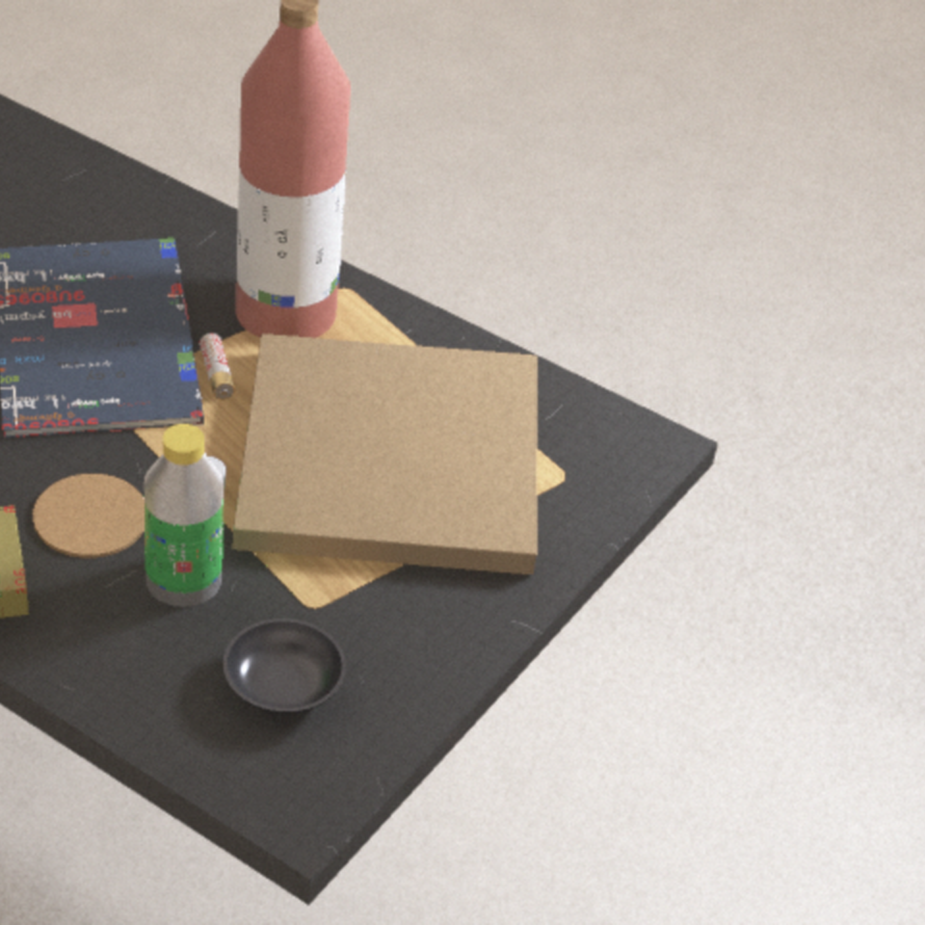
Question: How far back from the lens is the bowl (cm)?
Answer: 159 cm

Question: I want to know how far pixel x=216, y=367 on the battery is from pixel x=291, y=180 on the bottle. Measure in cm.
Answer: 17 cm

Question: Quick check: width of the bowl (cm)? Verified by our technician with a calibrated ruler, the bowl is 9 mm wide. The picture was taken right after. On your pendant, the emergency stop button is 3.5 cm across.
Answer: Roughly 9 cm. The 9 mm figure must have the wrong number or unit.

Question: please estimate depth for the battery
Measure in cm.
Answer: 181 cm

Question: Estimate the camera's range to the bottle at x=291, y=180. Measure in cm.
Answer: 174 cm

